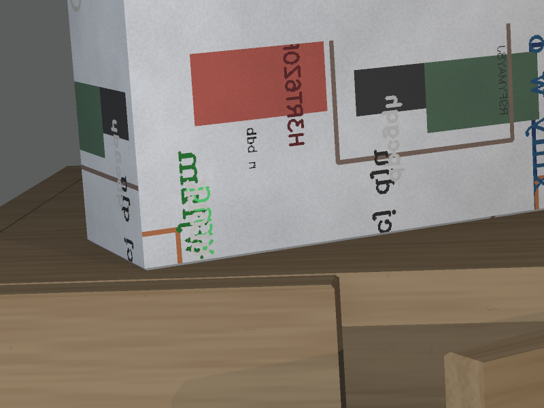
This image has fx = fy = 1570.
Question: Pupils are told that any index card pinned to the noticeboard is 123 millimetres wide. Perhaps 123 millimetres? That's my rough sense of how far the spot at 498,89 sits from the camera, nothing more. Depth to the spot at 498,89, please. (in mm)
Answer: 501

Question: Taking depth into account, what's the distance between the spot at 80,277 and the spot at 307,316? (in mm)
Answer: 72

